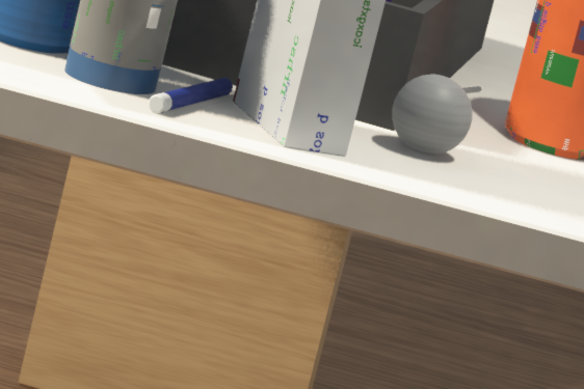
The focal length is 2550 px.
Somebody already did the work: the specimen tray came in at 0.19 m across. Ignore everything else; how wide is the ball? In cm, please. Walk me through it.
Distance ≈ 150.0 cm
Edges: (392, 114), (471, 114)
Size in pixels = 471 - 392 = 79 px
Real size = distance * size in pixels / focal length = 150.0 * 79 / 2550 = 4.6 cm
